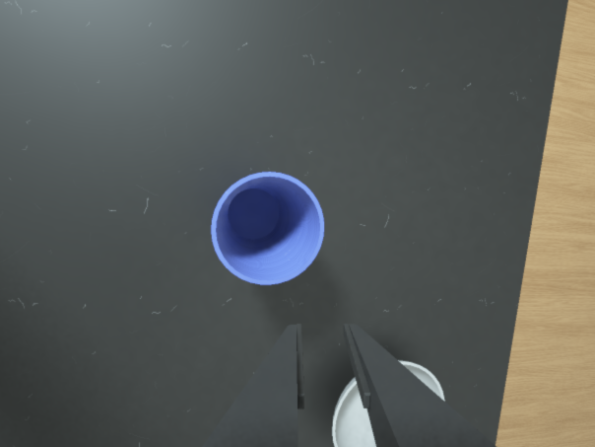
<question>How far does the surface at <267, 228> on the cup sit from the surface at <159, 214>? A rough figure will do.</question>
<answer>0.1 m</answer>
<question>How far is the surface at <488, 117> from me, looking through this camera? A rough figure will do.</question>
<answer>0.39 m</answer>
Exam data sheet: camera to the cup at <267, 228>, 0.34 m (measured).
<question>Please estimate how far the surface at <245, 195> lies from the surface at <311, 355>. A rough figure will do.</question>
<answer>0.18 m</answer>
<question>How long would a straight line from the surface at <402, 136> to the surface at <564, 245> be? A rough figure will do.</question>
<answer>1.43 m</answer>
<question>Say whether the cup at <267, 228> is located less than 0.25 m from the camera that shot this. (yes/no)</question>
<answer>no</answer>
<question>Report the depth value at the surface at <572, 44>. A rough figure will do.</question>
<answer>1.29 m</answer>
